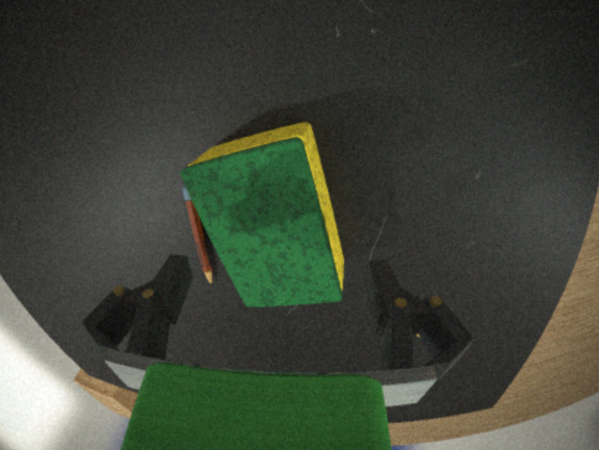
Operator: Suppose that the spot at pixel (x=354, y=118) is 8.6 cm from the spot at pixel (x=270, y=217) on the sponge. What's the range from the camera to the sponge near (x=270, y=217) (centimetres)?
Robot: 17.2
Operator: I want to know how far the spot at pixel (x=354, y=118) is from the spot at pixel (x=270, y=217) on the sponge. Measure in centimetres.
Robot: 8.6
